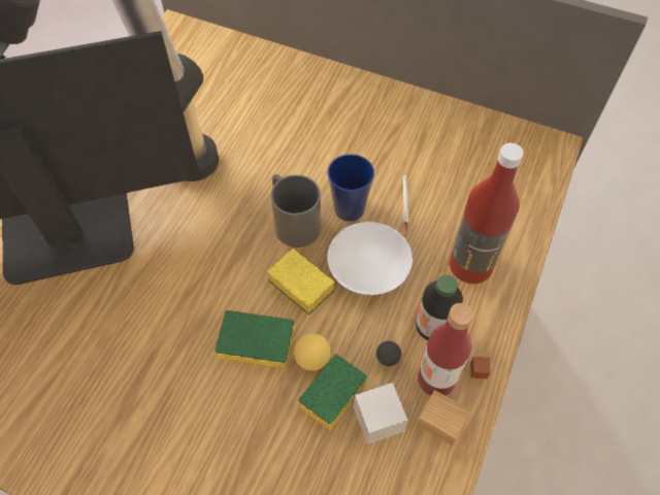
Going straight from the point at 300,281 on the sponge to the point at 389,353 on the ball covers 0.19 meters.
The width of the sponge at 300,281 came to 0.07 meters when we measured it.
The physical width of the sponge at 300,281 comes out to 0.07 meters.
